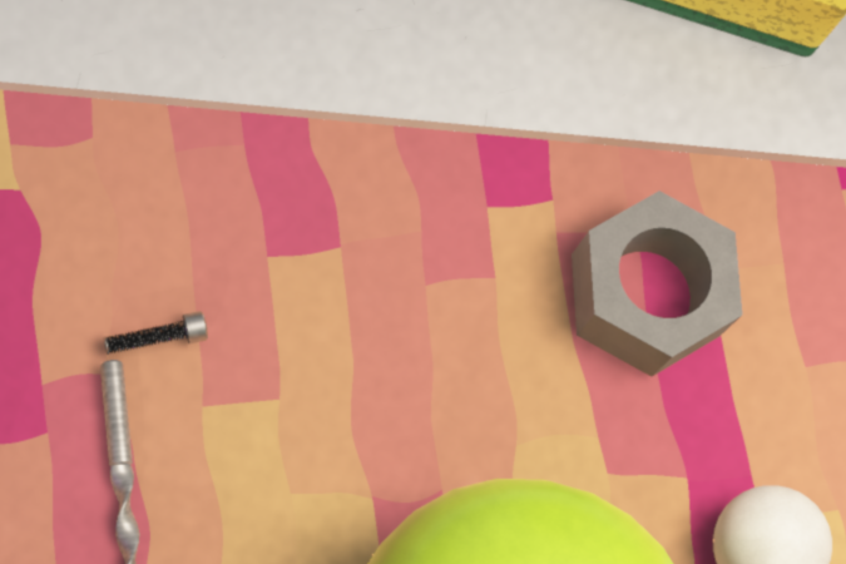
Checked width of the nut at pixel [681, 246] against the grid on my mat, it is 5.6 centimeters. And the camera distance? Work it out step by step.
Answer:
Actual size = 5.6 cm (from the question)
Opposite edges: (576, 329), (735, 235)
Size in the image = sqrt((735 - 576)^2 + (329 - 235)^2) = 185 px
Focal length ≈ 2220 px
Depth = focal length * actual size / size in the image = 2220 * 5.6 / 185 = 67.2 cm
